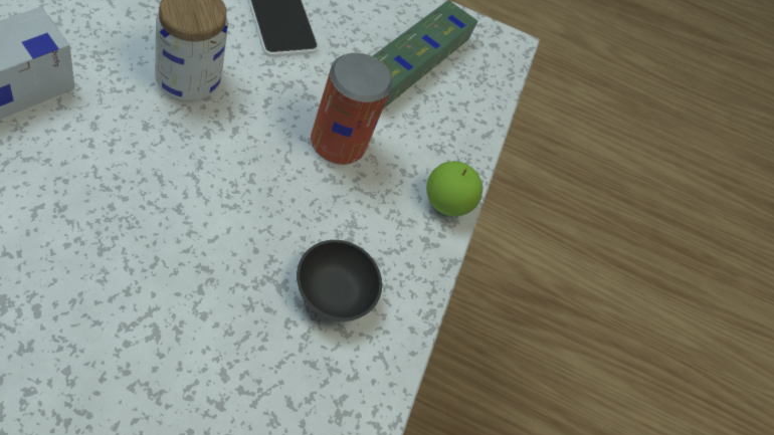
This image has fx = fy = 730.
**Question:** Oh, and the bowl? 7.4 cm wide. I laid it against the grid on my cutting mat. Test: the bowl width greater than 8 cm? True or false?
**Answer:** false

